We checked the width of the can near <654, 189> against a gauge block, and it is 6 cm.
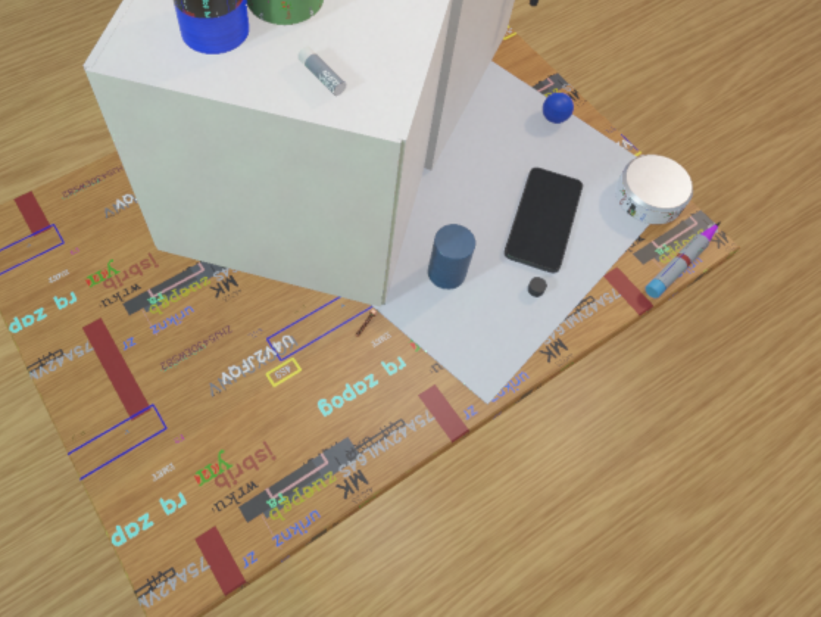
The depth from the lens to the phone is 66 cm.
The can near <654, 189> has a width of 6 cm.
